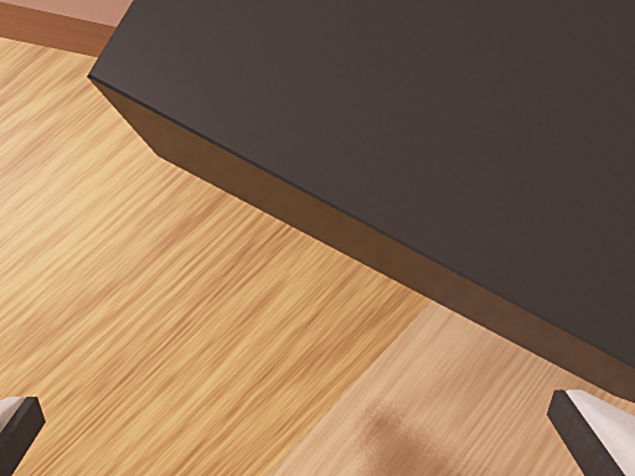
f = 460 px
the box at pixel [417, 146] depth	0.123 m
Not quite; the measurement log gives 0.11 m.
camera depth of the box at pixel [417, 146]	0.11 m
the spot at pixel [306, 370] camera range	0.177 m
